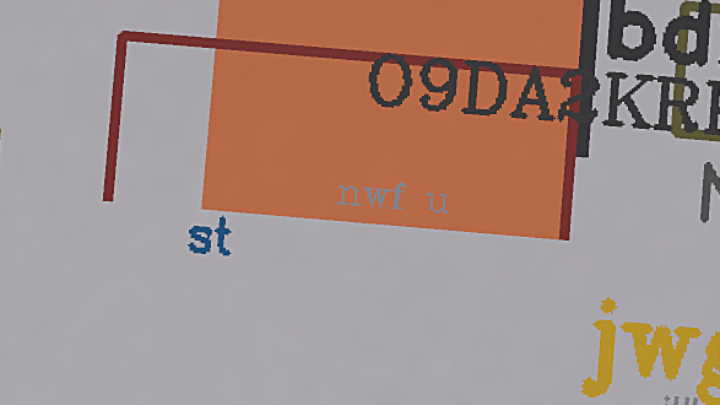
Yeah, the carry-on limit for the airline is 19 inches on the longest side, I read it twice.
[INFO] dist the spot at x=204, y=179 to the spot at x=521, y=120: 2.1 inches
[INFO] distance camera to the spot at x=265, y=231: 25.6 inches
